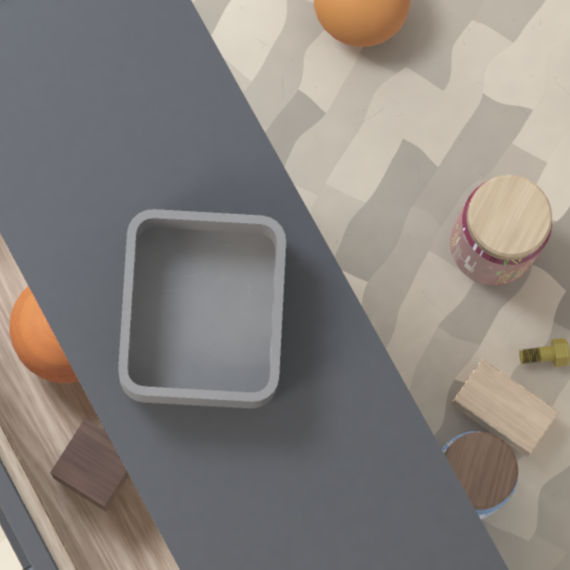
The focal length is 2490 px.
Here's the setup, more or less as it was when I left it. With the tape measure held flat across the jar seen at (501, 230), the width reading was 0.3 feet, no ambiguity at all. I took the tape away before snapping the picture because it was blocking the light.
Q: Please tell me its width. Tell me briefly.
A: Using the given value, 0.3 feet.
